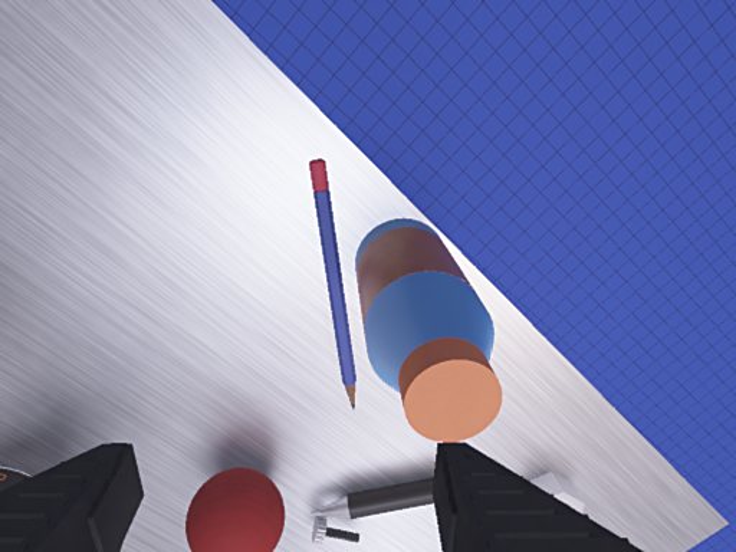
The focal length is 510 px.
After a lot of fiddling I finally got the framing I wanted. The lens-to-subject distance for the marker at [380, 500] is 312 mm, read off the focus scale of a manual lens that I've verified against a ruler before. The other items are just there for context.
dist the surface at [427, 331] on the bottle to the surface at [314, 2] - 149 mm.
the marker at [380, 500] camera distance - 312 mm.
